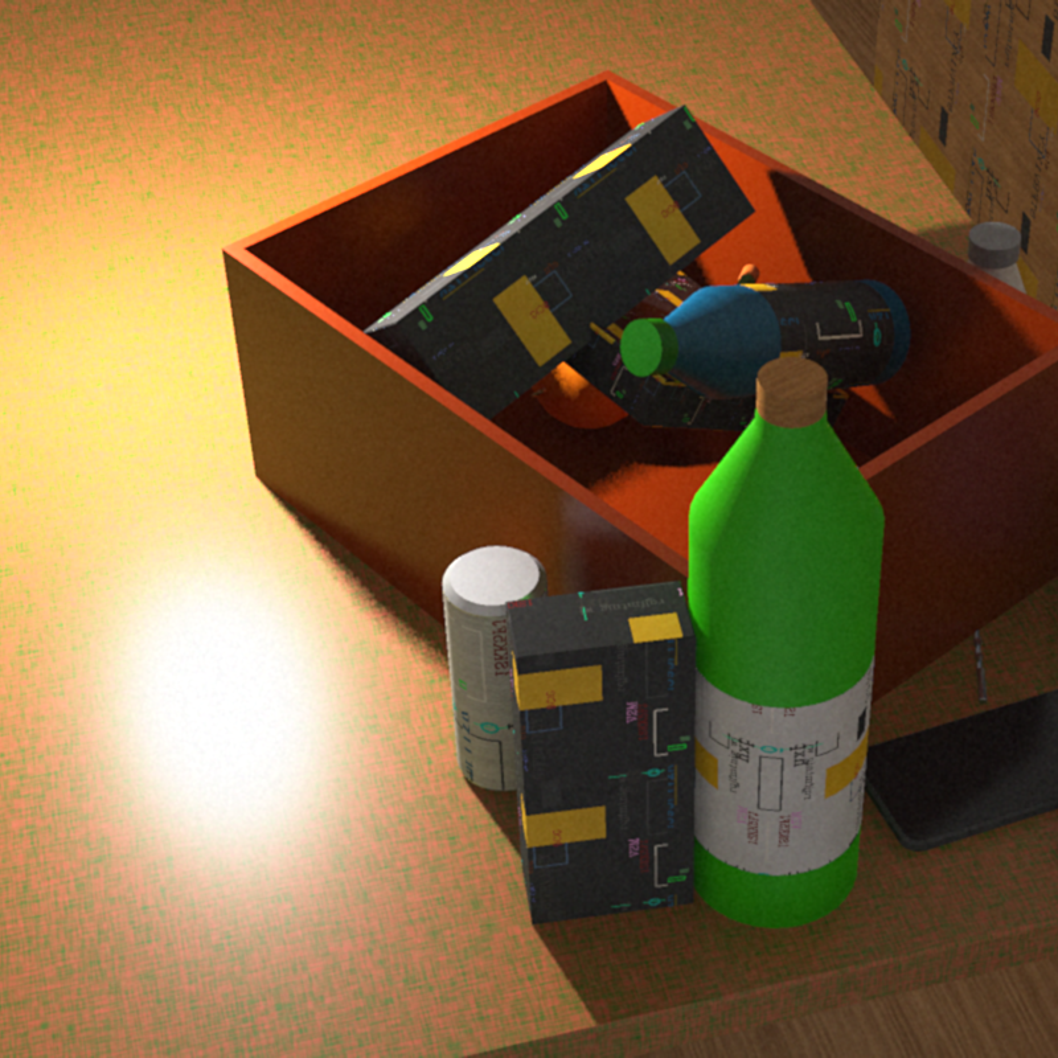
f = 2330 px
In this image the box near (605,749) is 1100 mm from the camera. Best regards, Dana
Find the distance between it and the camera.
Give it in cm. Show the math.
Depth = 110.0 cm (your figure)
So the depth is 110.0 cm.
